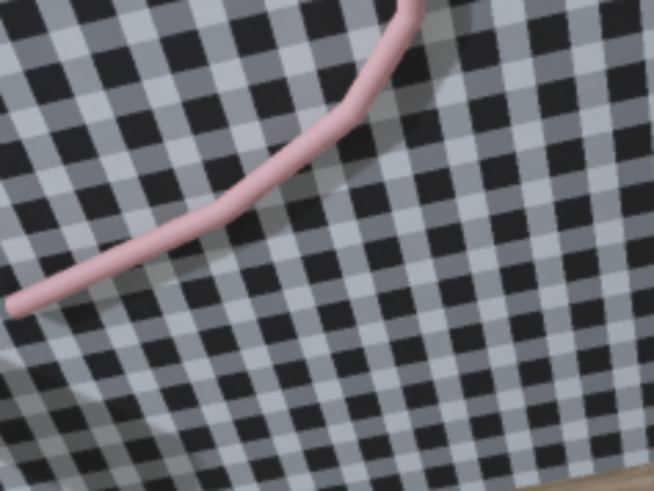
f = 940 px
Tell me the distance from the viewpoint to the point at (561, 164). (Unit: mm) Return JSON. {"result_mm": 198}
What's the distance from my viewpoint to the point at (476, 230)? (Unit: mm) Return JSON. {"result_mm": 207}
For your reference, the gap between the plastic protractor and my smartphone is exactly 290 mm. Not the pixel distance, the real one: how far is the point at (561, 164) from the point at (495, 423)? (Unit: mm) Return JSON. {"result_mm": 73}
